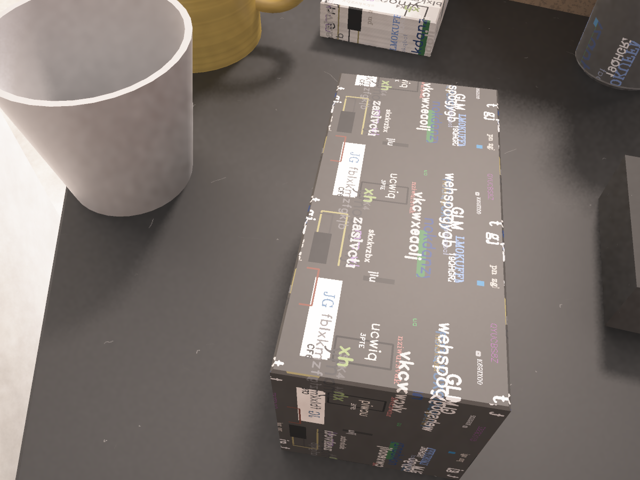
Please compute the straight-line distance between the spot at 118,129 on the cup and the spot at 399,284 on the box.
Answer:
~0.125 m
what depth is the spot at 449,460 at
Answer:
~0.18 m
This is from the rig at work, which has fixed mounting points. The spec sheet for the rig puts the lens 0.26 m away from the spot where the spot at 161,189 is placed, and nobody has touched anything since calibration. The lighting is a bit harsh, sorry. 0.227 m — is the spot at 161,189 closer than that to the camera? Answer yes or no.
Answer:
No
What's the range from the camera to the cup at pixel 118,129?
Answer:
~0.215 m
